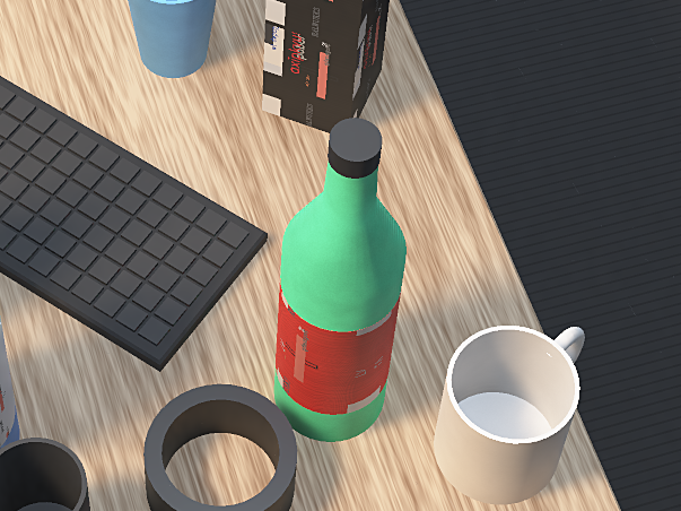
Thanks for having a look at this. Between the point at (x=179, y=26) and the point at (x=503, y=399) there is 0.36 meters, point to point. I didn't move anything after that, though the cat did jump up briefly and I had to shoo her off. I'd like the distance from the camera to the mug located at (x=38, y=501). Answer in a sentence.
It's 1.35 meters away.
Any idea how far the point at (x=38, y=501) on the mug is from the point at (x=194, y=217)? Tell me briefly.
Straight line: 0.24 meters.
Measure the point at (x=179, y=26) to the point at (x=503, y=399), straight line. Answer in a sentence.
It's 0.36 meters, as stated.
